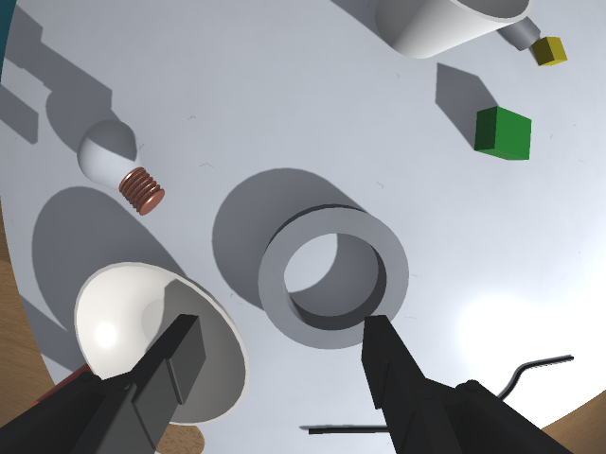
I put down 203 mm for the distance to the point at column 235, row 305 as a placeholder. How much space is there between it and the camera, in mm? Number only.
236
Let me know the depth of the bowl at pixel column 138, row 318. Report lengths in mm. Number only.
233
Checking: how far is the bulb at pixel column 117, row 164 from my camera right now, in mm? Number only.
173
